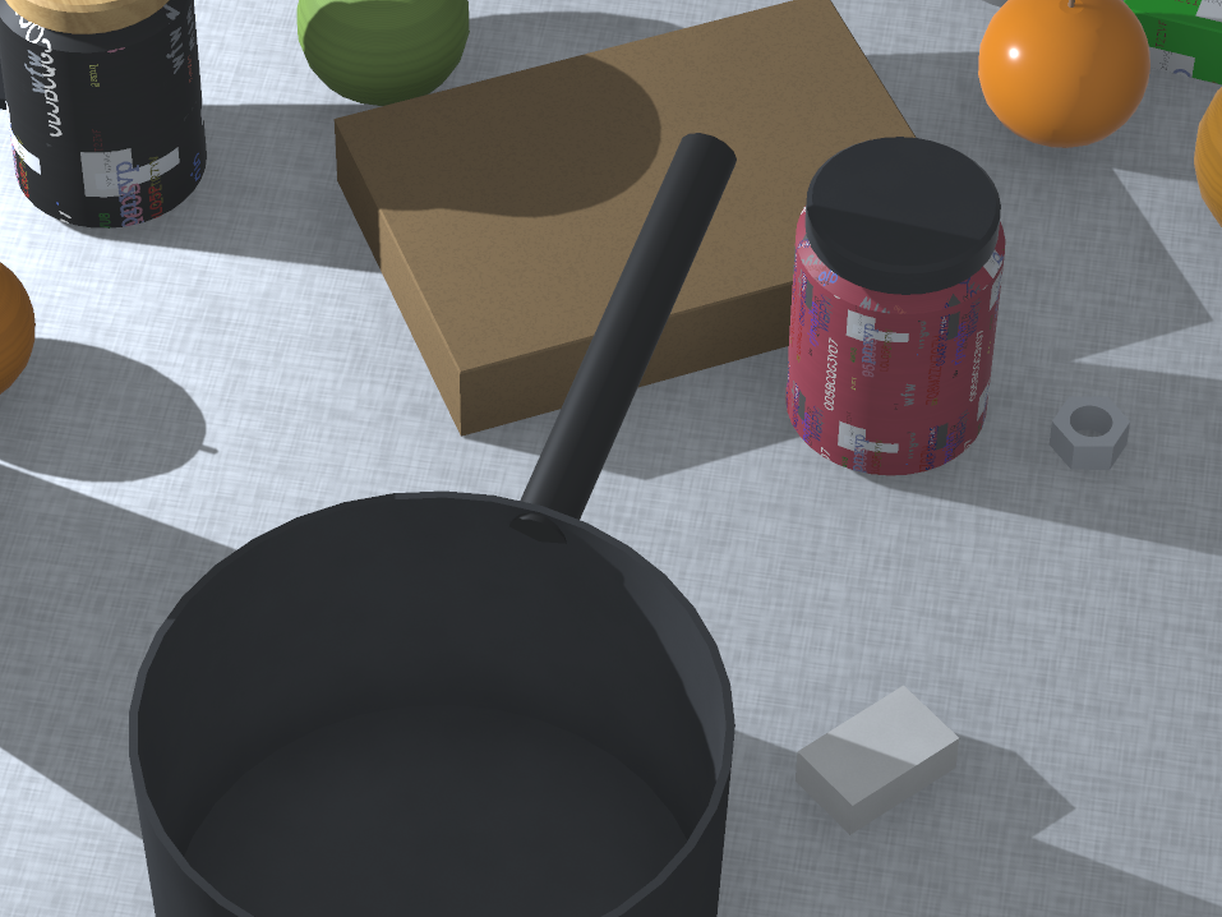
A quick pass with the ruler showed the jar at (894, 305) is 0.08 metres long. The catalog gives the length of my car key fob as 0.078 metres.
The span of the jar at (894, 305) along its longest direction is 0.08 metres.
